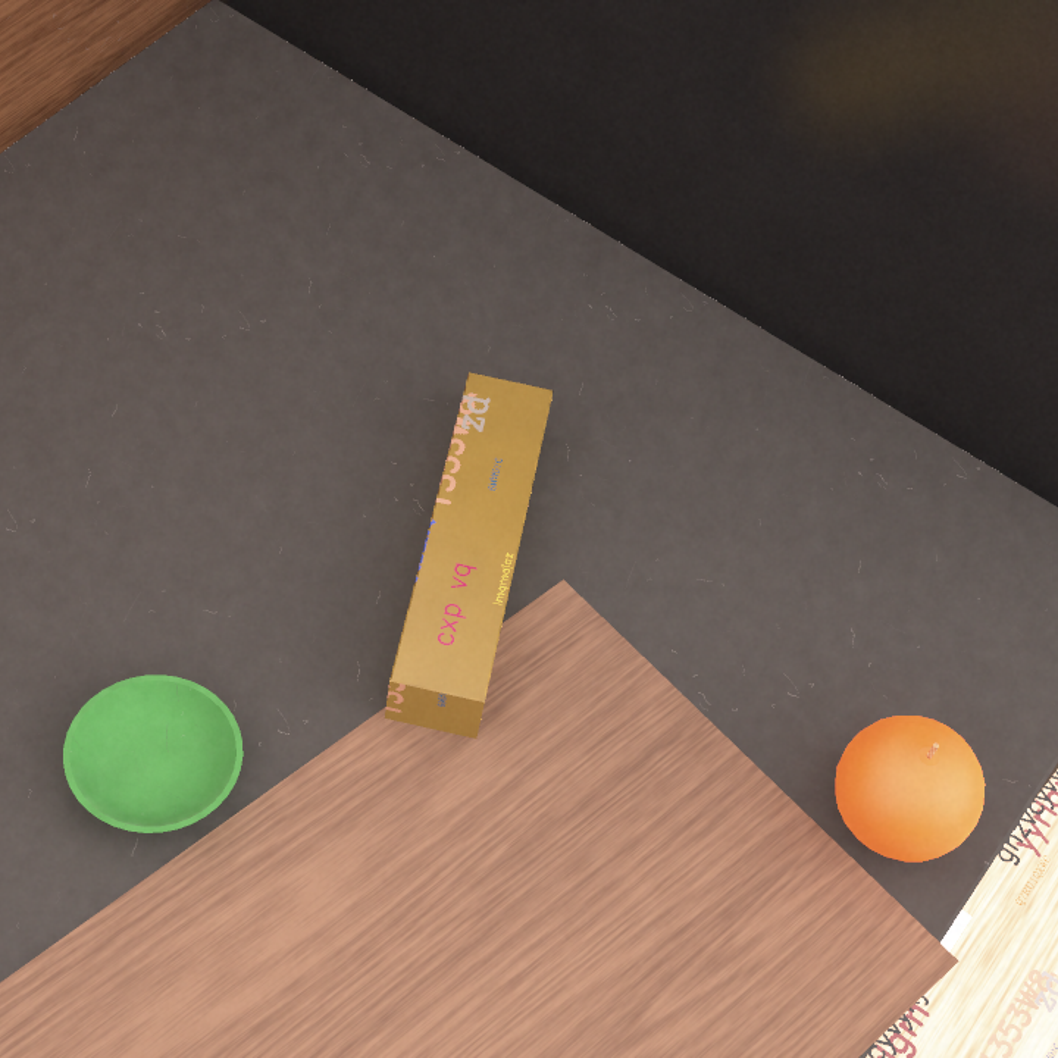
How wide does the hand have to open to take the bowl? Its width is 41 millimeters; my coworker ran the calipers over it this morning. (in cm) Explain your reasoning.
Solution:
Physical span = 4.1 cm, as given
So the width is 4.1 cm.
